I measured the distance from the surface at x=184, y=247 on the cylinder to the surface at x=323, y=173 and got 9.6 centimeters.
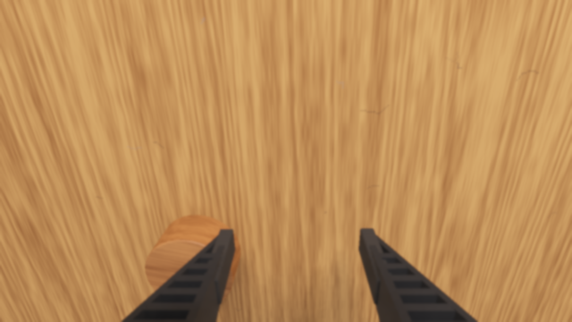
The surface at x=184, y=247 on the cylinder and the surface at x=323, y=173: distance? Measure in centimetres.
9.6 centimetres.
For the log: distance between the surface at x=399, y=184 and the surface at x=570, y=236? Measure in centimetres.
~11.9 centimetres.
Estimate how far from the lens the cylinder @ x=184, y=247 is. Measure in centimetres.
~19.1 centimetres.
